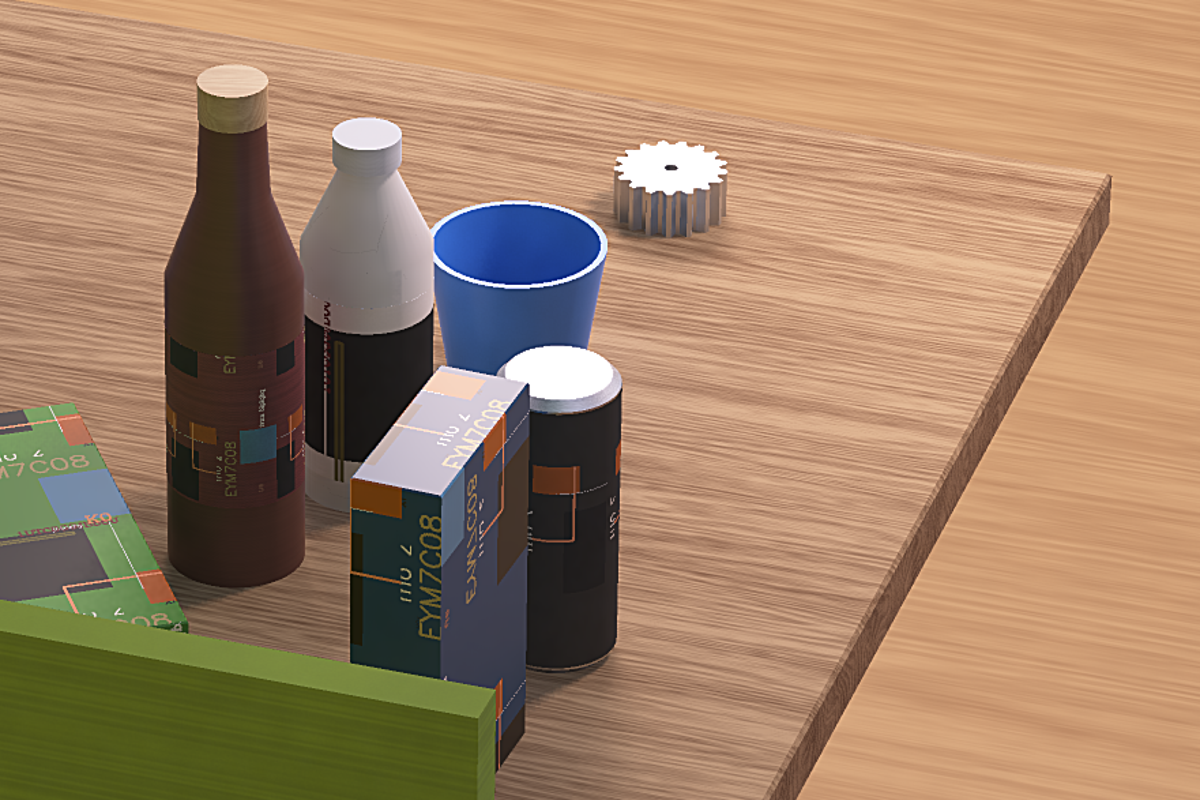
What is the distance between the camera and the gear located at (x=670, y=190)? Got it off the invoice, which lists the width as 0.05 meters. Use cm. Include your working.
Real size = 5.0 cm (as stated)
Endpoints: (614, 190), (726, 190)
Size in pixels = 726 - 614 = 112 px
Focal length ≈ 7710 px
Distance from the camera = focal length * real size / size in pixels = 7710 * 5.0 / 112 = 344.2 cm
